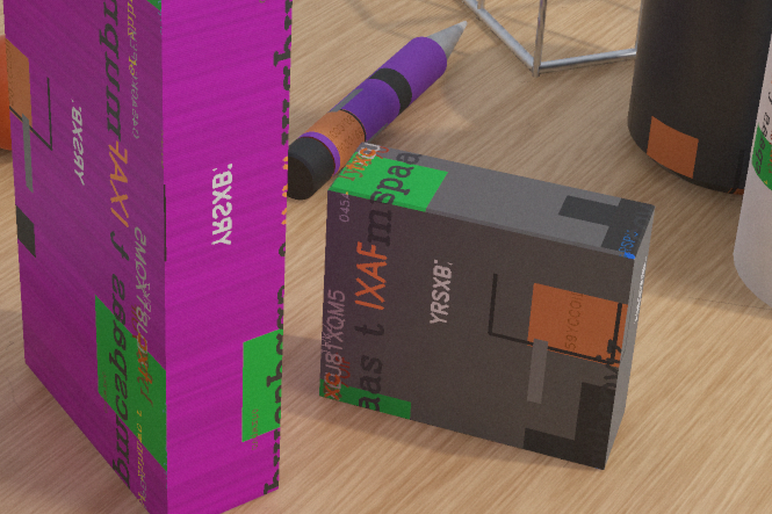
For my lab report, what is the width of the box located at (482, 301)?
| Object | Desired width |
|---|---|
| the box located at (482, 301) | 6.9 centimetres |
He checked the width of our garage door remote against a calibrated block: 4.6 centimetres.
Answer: About 8.9 centimetres.
